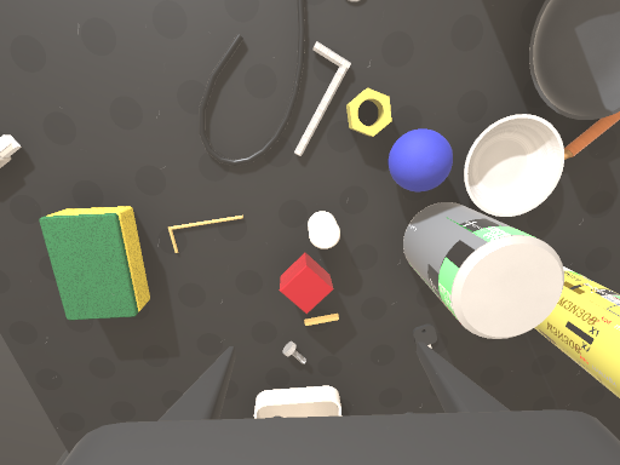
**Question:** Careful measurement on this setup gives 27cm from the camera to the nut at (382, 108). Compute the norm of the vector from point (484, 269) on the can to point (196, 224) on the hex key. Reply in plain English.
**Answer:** I get 23.1cm.

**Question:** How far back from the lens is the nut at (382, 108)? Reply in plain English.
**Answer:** According to the information above, 27cm.

